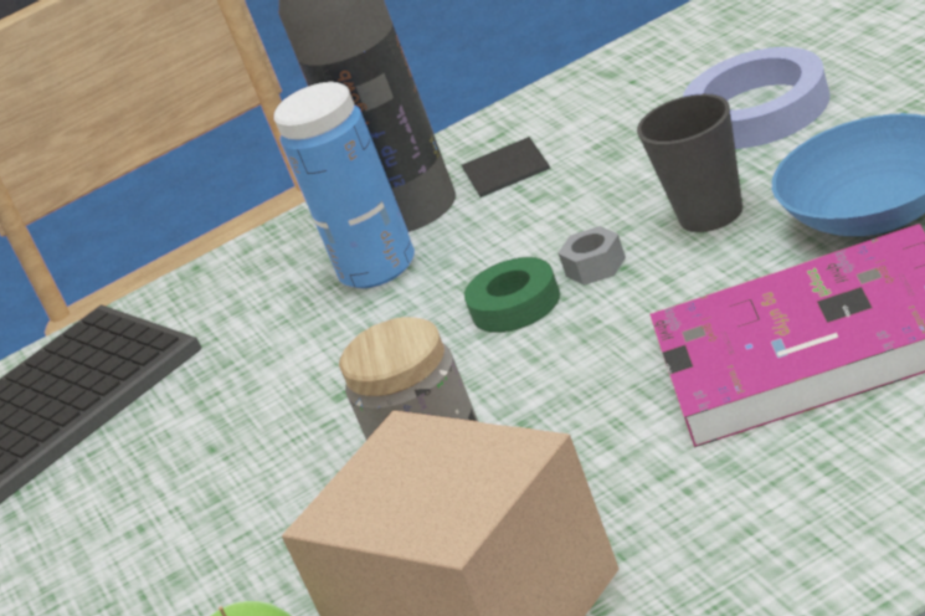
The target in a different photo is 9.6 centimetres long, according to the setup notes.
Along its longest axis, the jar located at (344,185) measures 15.2 centimetres.
